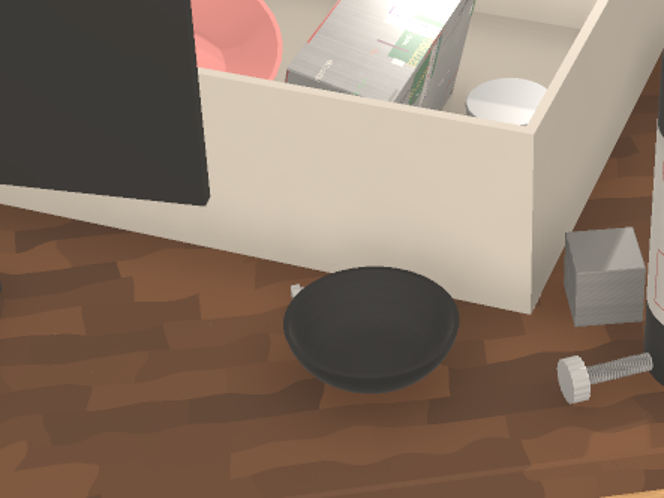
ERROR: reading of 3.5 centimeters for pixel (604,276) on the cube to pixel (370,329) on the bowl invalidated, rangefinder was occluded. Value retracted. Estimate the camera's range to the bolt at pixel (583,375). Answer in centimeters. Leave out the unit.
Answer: 105.7
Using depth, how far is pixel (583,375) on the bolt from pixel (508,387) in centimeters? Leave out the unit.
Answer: 4.6
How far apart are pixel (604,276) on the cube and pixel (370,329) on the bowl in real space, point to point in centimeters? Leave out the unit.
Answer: 13.1
